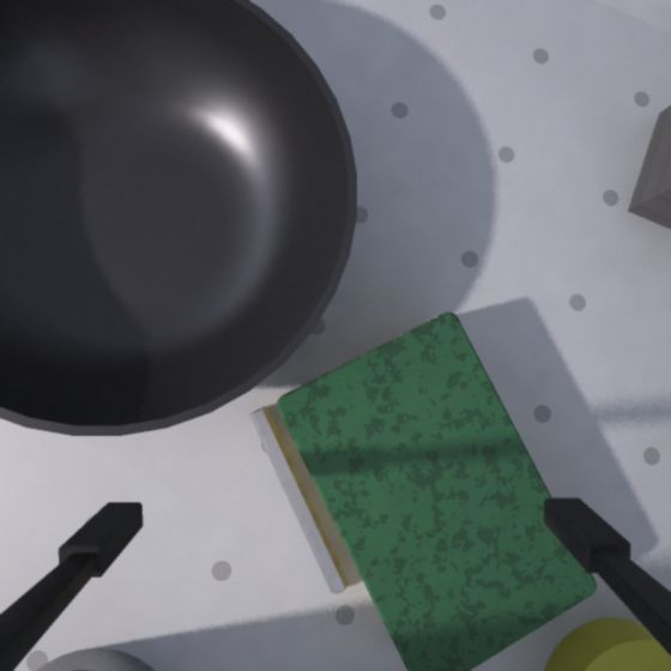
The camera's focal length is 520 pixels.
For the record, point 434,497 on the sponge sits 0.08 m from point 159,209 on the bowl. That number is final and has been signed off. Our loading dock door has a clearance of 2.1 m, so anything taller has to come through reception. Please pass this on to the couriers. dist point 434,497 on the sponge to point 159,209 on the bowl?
0.08 m.
